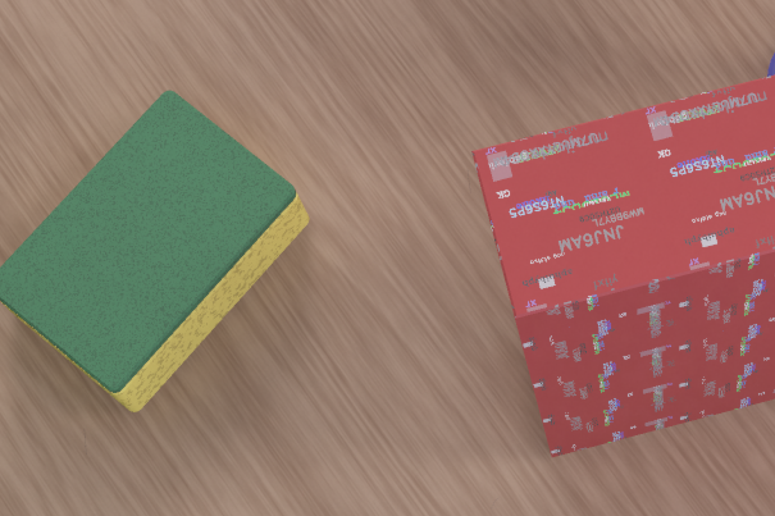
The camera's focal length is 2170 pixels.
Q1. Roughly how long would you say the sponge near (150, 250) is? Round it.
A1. 4 inches

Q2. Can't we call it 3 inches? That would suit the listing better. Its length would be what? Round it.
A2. 4 inches

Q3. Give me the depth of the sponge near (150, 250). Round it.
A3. 35 inches

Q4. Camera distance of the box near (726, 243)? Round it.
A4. 28 inches

